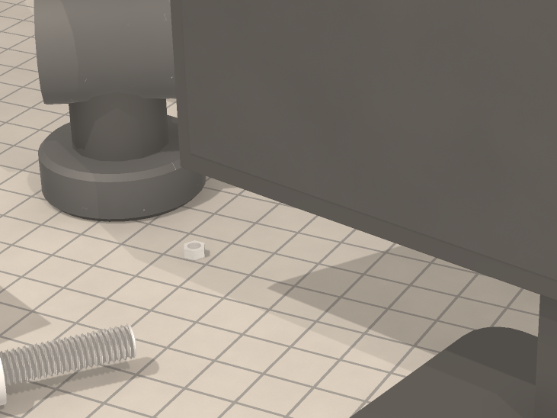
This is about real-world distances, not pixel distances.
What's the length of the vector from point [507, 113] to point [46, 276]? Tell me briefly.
Estimated: 0.369 m.
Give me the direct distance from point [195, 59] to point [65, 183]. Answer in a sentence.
I get 0.22 m.
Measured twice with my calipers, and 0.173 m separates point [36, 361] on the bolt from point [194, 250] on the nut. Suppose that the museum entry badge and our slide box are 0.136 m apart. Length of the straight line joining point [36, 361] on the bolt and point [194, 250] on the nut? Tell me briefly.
Based on your figure, 0.173 m.
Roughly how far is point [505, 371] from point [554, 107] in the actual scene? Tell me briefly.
Straight line: 0.196 m.
